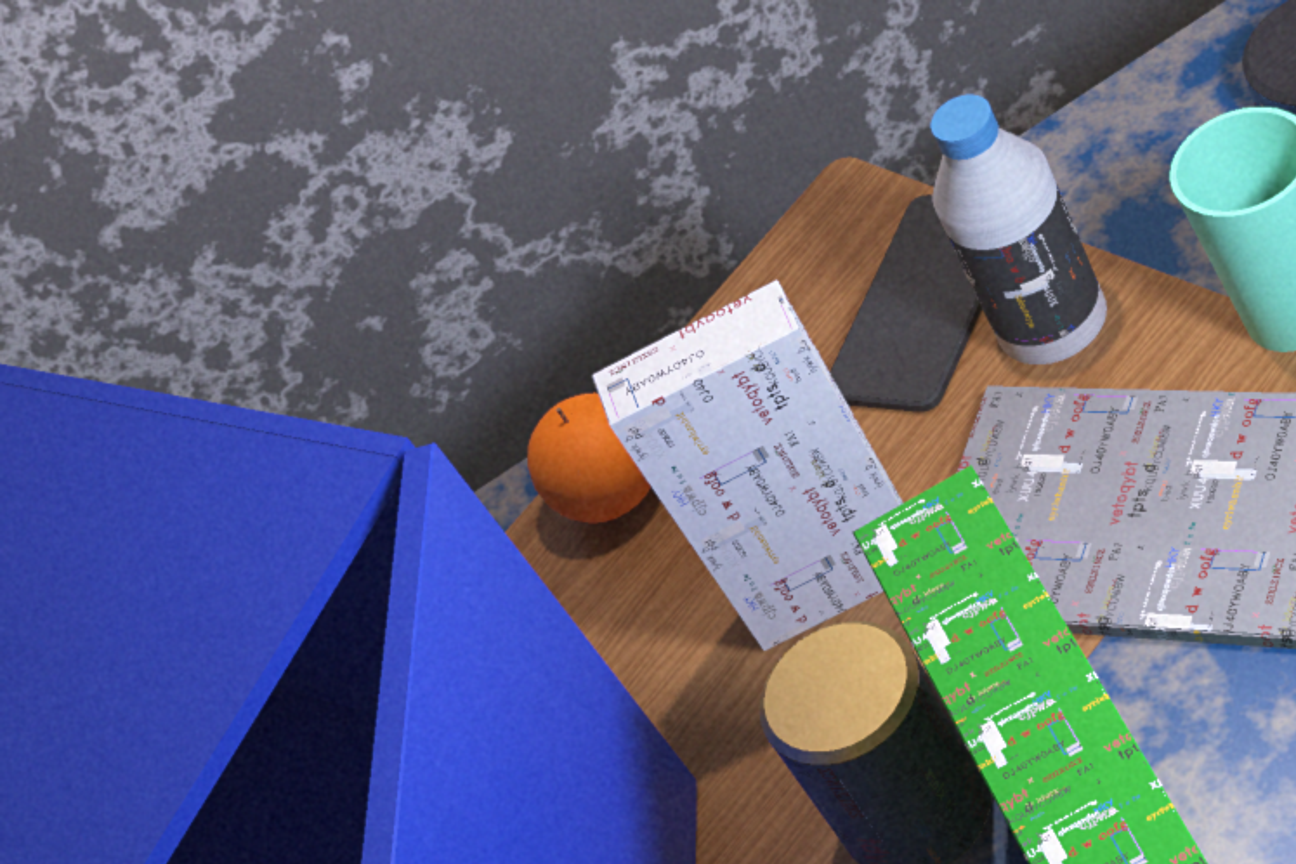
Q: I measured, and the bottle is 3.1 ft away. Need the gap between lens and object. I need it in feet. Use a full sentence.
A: Measured from the camera, the bottle is 3.1 ft away.
